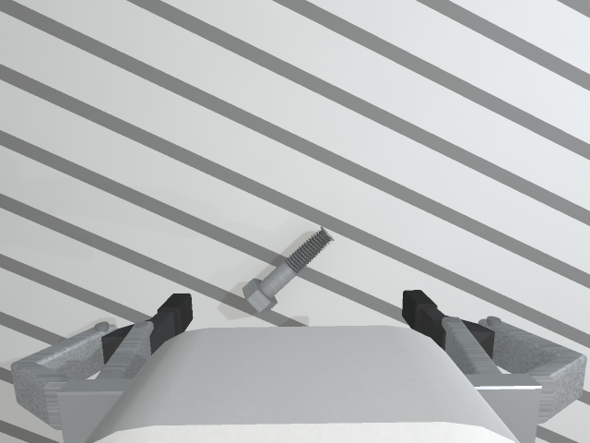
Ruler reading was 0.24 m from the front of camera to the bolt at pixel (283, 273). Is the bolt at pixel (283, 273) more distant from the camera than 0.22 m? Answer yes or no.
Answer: Yes.
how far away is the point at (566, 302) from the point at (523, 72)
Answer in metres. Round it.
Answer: 0.19 m.
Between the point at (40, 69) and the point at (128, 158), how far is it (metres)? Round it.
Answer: 0.09 m.
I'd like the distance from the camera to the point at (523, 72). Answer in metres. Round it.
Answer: 0.24 m.
